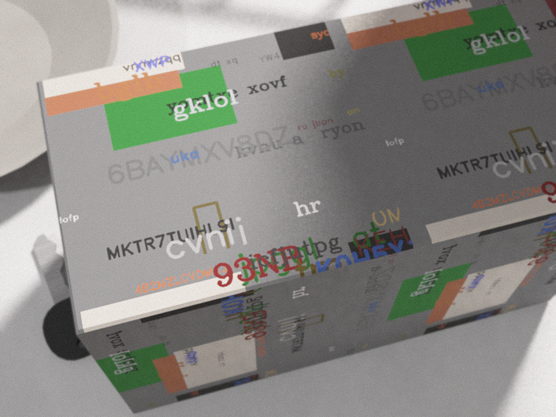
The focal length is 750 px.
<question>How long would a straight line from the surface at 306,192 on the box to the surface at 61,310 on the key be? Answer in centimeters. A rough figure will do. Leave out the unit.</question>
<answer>12</answer>
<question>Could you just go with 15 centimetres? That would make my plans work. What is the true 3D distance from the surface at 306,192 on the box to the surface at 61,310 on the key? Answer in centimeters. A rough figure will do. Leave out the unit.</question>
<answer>12</answer>
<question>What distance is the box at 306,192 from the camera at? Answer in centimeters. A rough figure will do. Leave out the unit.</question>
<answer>21</answer>
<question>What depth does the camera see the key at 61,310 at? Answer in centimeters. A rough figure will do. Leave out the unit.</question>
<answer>28</answer>
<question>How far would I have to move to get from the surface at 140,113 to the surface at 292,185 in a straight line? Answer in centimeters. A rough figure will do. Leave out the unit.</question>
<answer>5</answer>
